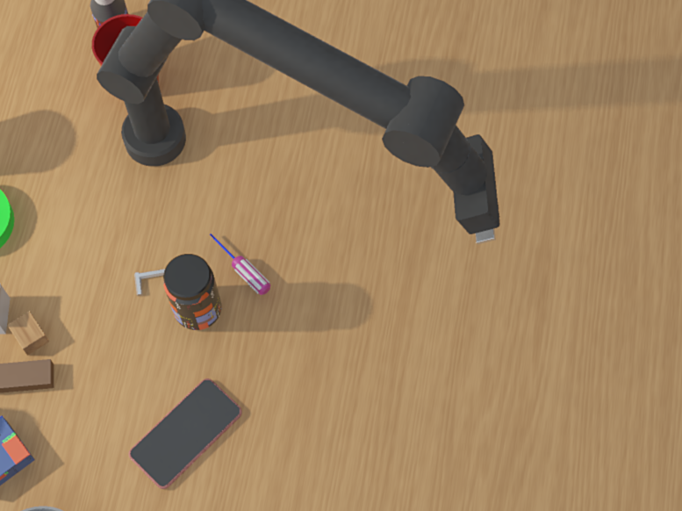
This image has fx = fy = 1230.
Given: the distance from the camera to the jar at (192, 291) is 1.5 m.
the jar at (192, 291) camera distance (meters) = 1.5
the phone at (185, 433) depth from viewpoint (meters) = 1.54
